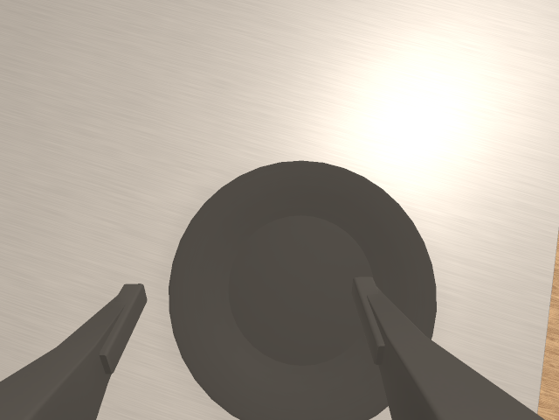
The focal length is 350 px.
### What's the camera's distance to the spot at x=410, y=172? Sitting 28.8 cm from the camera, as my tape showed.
28.8 cm

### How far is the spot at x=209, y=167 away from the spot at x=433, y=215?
18.8 cm

